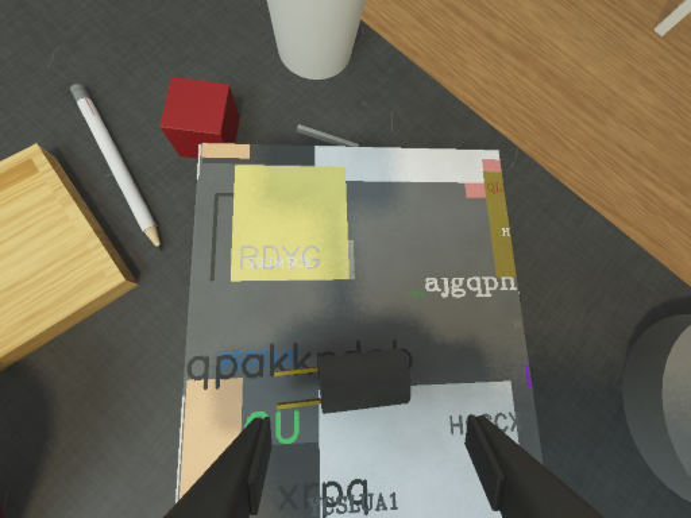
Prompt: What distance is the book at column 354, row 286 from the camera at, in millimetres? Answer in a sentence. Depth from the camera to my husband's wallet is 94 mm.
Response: Measured from the camera, the book at column 354, row 286 is 174 mm away.

